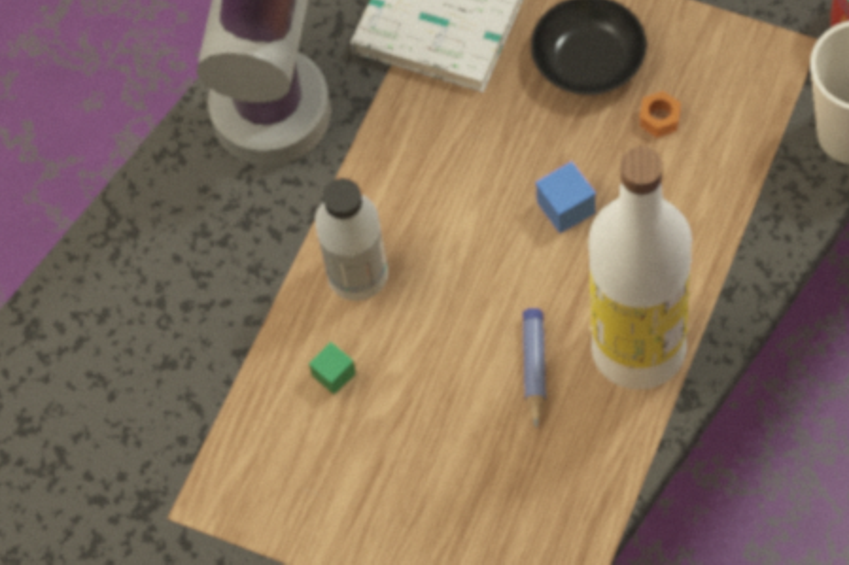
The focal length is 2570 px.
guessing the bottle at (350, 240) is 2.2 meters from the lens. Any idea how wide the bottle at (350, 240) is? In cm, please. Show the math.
Depth ~ 201.6 cm
Edge pixels: (319, 245), (381, 233)
Apparent size = sqrt((381 - 319)**2 + (245 - 233)**2) = 63 px
Actual size = depth * apparent size / focal length = 201.6 * 63 / 2570 = 4.9 cm
